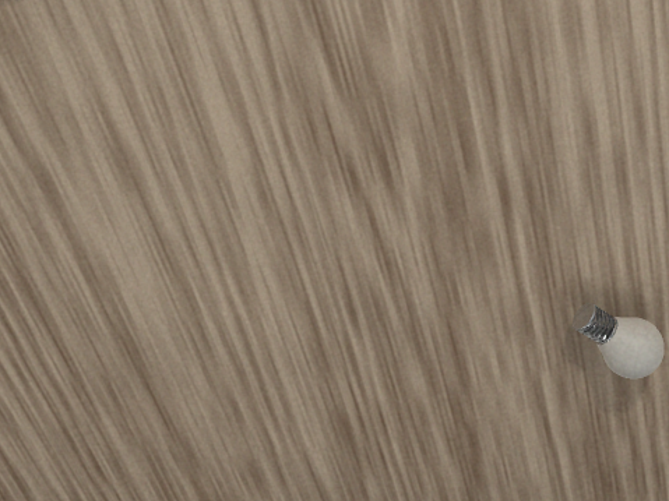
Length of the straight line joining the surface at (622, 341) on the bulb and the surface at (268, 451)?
18.4 centimeters

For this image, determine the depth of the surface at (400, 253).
47.8 centimeters

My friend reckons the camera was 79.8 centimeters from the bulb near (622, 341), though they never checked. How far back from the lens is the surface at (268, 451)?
55.4 centimeters

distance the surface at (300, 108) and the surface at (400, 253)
8.1 centimeters

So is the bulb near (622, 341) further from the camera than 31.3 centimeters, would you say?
Yes

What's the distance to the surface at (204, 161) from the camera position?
45.3 centimeters

